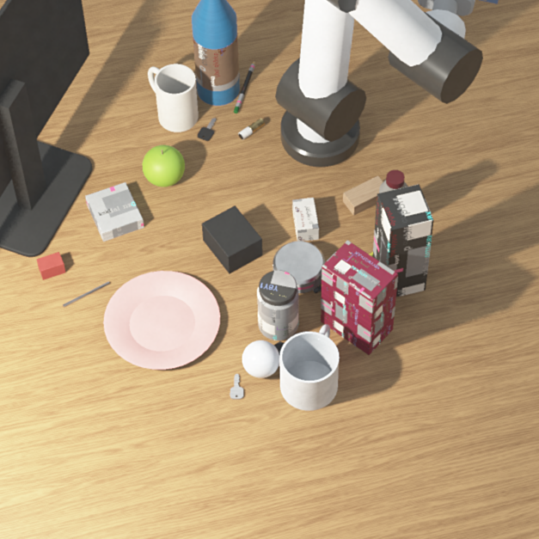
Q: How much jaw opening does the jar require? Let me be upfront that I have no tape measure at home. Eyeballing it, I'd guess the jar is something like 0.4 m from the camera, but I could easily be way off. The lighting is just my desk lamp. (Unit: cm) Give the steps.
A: Depth ≈ 257.2 cm
Opposite edges: (258, 305), (297, 305)
Size in pixels = 297 - 258 = 39 px
Focal length ≈ 1660 px
Real size = depth × size in pixels / focal length = 257.2 × 39 / 1660 = 6.0 cm
